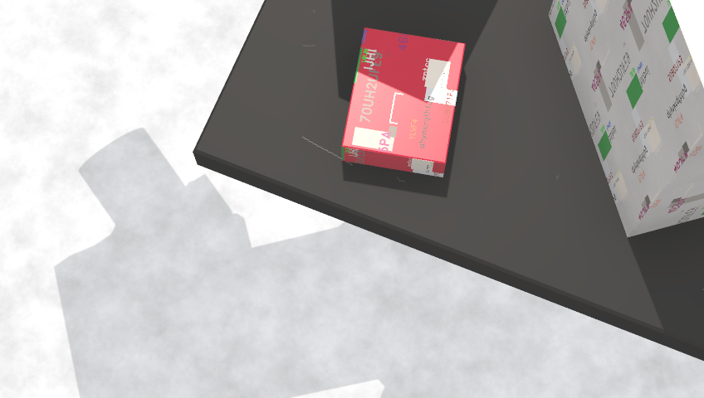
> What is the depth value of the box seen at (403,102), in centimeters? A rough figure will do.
78
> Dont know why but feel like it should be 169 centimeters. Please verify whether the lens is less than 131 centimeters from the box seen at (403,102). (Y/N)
Y.
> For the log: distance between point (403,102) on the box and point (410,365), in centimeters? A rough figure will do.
95
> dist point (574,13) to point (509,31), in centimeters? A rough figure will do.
6
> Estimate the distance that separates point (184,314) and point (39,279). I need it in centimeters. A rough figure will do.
21
